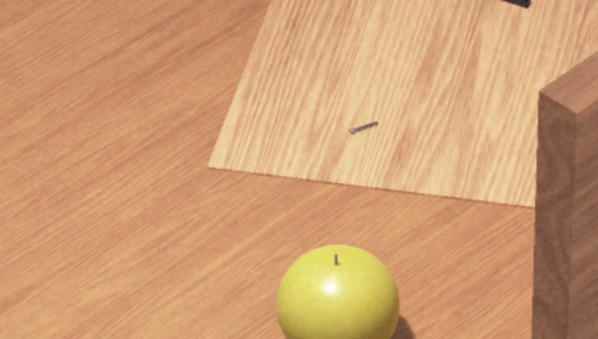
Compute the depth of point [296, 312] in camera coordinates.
approx. 1.6m
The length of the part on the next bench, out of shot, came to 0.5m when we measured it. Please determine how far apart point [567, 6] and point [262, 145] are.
approx. 0.3m
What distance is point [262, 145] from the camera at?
approx. 1.8m
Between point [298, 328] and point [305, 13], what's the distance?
approx. 0.4m
